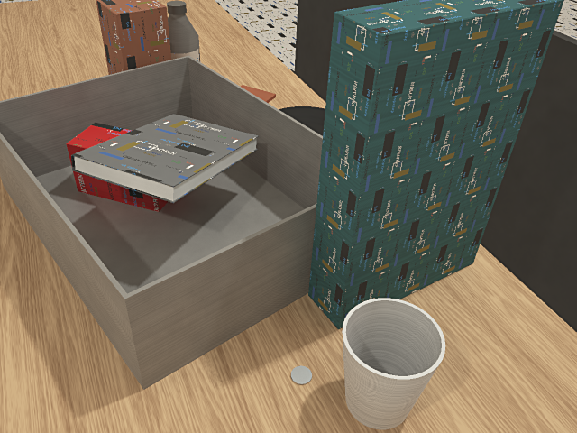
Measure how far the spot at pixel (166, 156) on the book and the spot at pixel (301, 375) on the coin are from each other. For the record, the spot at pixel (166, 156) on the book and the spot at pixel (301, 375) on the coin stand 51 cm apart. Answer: 51 cm
